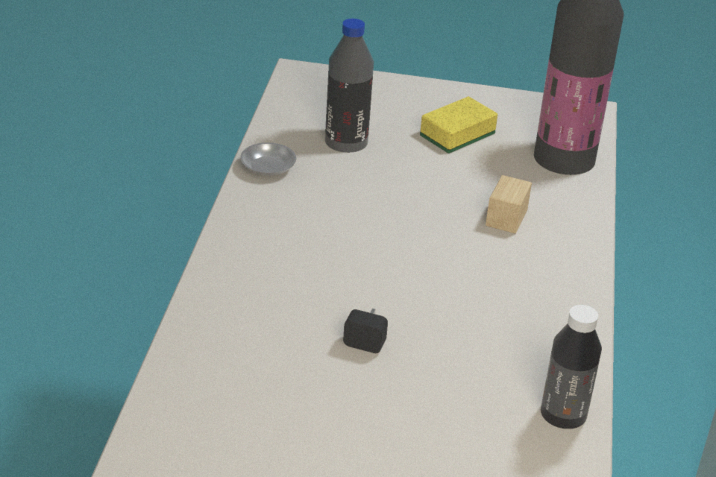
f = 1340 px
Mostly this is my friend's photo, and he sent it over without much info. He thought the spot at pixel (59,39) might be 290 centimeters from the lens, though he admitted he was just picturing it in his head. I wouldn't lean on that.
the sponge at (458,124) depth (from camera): 190 centimeters
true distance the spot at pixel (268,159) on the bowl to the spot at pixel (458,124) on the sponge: 27 centimeters
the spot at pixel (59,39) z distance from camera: 377 centimeters
